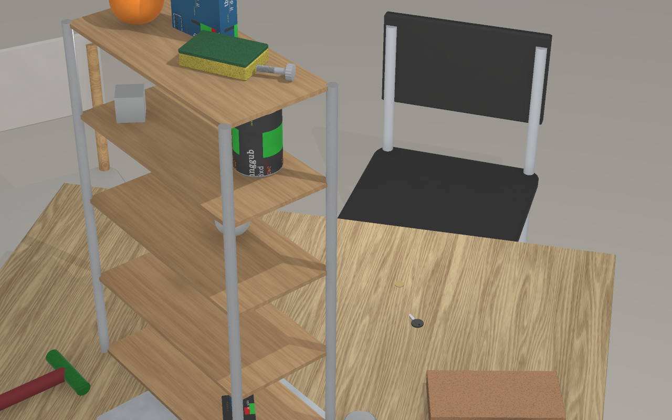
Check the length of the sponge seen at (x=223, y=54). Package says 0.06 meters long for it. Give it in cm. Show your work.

Actual size = 6.0 cm (from the question)
So the length is 6.0 cm.
